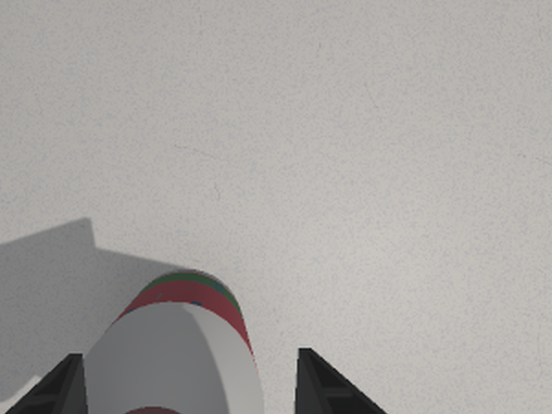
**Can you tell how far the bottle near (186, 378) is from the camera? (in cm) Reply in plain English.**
The camera is 14.9 cm from the bottle near (186, 378).

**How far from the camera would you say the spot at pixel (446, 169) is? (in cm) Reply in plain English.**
It's roughly 30.9 cm from the lens.

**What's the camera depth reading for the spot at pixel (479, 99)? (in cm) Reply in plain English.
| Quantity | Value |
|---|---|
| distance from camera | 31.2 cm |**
From what you told me, 31.2 cm.

